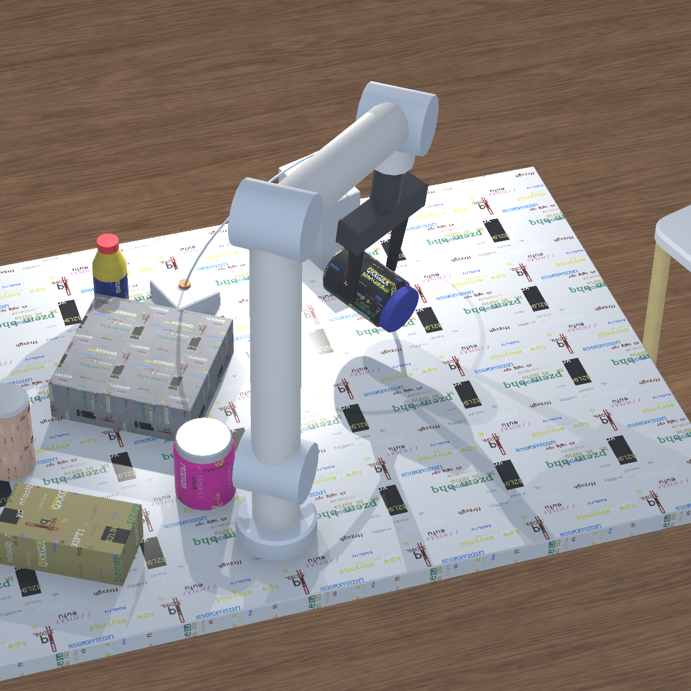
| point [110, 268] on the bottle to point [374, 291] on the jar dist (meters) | 0.37 |
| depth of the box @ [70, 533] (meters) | 2.89 |
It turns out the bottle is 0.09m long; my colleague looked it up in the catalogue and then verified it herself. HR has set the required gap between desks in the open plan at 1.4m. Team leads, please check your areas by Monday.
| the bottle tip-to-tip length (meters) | 0.09 |
